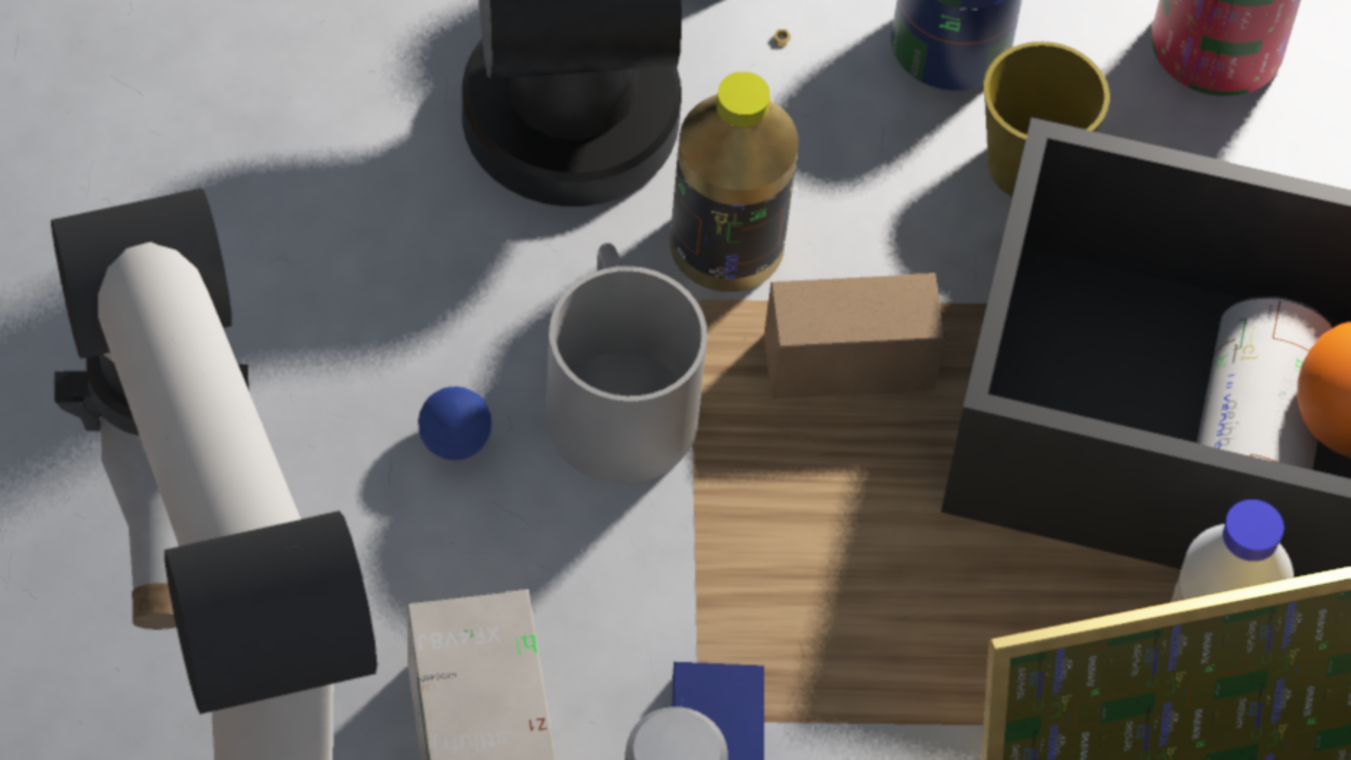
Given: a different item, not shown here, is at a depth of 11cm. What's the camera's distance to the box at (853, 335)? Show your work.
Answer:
Actual size ≈ 10.2 cm
Endpoints: (764, 340), (942, 331)
Apparent size = √((942 - 764)² + (340 - 331)²) = 178 px
Focal length ≈ 4130 px
Depth = focal length × actual size / apparent size = 4130 × 10.2 / 178 = 236.7 cm
